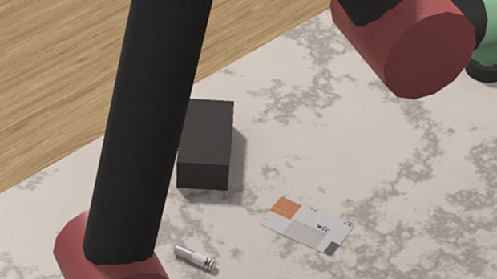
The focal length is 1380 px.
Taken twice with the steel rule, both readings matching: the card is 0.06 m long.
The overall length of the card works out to 0.06 m.
